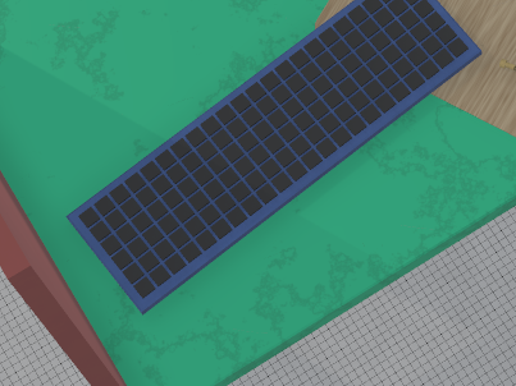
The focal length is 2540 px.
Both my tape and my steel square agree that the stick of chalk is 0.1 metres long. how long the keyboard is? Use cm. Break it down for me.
Distance: about 259.3 cm
Opposite edges: (104, 265), (441, 6)
Apparent size = sqrt((441 - 104)^2 + (265 - 6)^2) = 425 px
Actual size = distance * apparent size / focal length = 259.3 * 425 / 2540 = 43.4 cm
